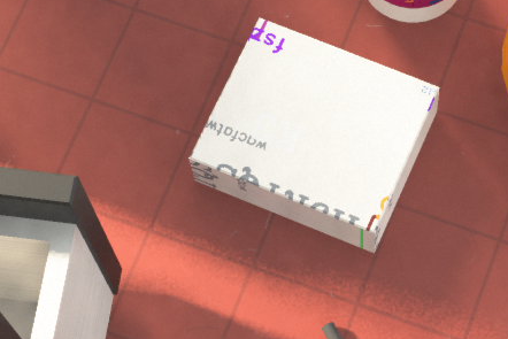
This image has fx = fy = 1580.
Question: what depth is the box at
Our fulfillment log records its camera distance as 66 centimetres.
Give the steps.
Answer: Distance = 66.0 cm (as stated)
So the depth is 66.0 cm.
